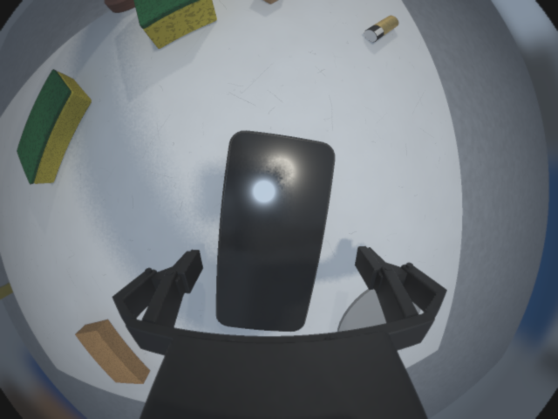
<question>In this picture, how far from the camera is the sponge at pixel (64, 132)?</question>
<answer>around 0.106 meters</answer>
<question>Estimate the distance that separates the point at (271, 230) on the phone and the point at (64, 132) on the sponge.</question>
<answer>around 0.217 meters</answer>
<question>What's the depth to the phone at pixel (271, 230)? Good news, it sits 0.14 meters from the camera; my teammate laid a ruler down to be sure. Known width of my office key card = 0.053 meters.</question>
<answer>0.14 meters</answer>
